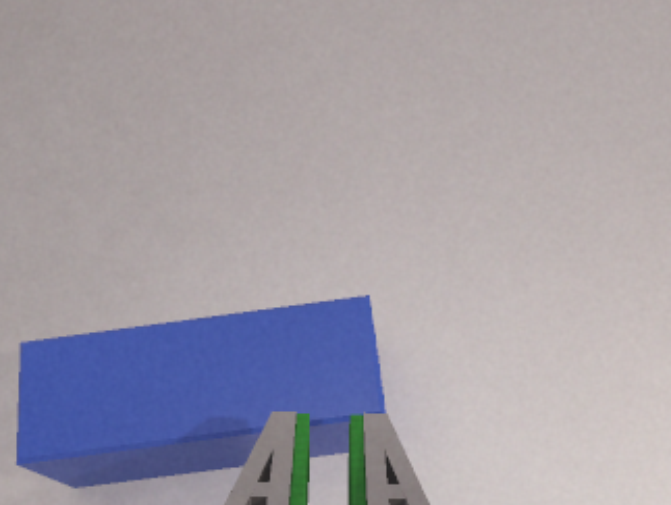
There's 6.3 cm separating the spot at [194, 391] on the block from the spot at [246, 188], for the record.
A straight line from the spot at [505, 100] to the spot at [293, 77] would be 5.1 cm long.
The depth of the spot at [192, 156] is 20.6 cm.
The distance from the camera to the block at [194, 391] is 15.2 cm.
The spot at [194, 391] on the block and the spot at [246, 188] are 6.3 cm apart.
